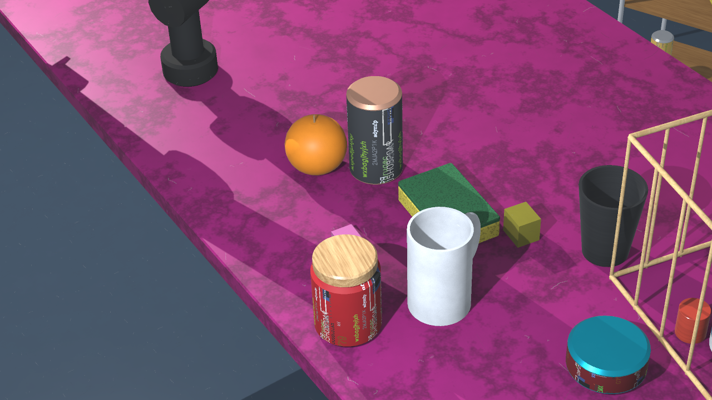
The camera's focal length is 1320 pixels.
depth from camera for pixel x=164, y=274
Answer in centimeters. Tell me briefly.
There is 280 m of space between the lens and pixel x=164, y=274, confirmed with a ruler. It looks closer to 282 centimeters, so I'd double-check that 280 m.
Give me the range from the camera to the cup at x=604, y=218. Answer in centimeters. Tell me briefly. The depth is 144 centimeters.
